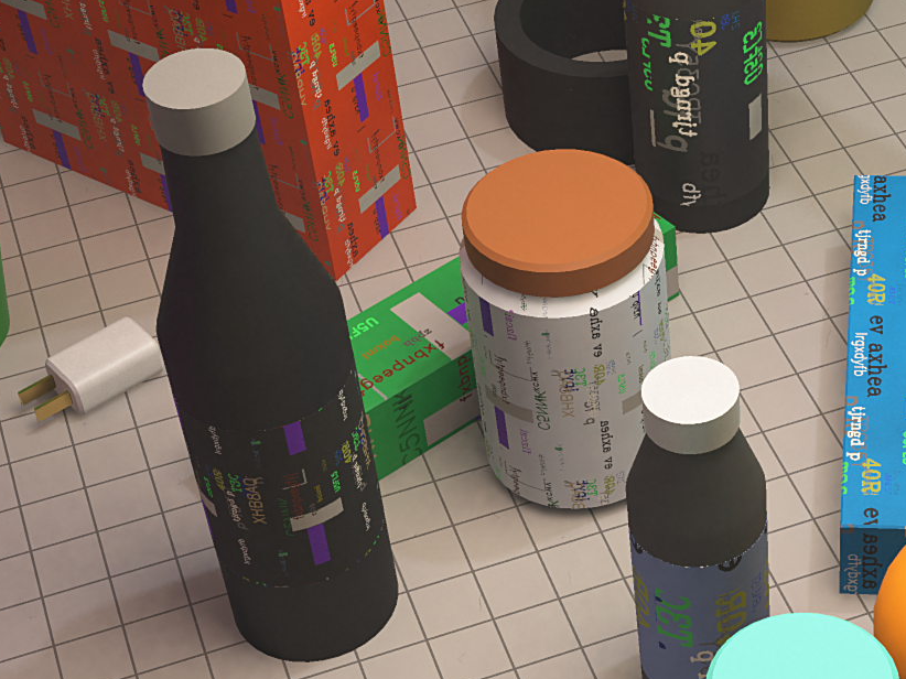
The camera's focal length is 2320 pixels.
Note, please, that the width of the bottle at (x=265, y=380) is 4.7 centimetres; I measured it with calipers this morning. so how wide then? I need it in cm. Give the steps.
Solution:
Real span ≈ 4.7 cm (your figure)
No estimate is needed, so the answer is 4.7 cm.
